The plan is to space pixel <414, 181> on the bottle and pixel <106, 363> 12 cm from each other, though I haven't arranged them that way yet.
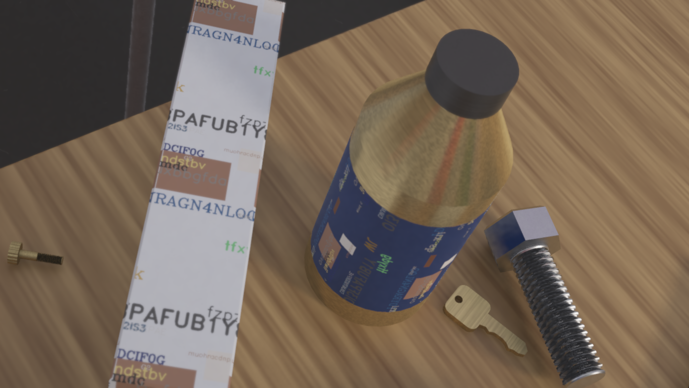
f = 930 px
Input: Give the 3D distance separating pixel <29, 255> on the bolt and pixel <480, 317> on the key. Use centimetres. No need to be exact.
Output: 20 cm
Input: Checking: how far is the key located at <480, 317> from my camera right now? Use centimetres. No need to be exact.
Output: 43 cm
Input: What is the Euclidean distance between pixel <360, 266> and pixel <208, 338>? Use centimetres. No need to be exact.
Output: 10 cm
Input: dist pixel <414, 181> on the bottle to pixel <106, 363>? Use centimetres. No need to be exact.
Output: 15 cm
